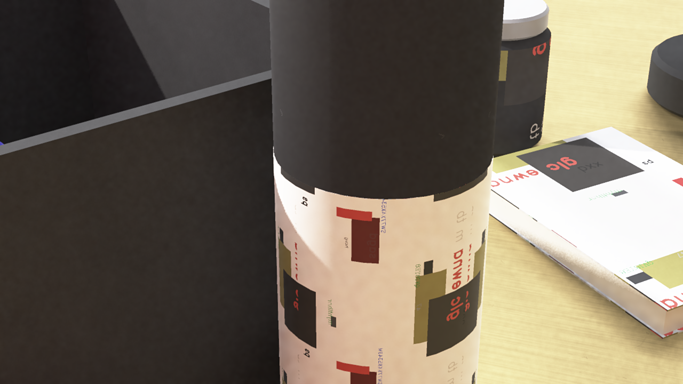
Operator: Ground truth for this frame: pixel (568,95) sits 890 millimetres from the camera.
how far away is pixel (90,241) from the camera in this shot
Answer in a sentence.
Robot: That's 447 millimetres.
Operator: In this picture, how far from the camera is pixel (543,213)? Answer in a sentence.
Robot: The camera is 681 millimetres from pixel (543,213).
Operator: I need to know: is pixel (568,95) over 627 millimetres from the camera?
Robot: Yes
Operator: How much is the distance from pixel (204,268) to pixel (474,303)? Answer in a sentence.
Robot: I get 120 millimetres.
